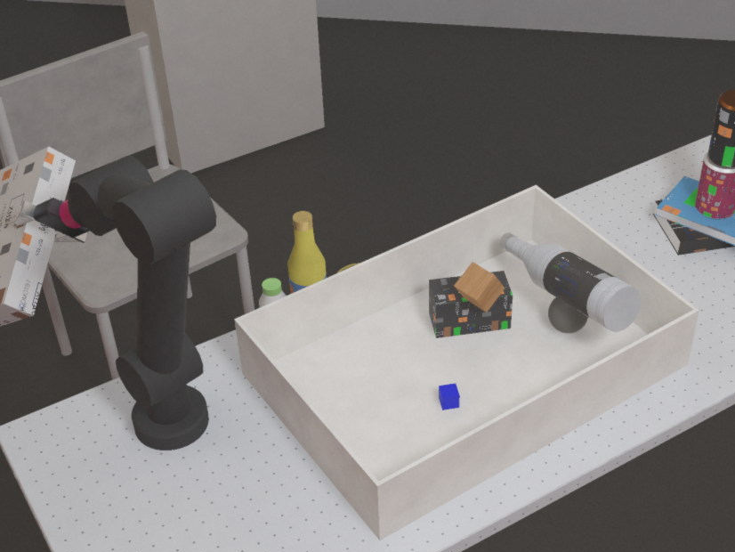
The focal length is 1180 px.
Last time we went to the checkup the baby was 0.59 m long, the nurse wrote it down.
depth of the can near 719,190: 2.07 m
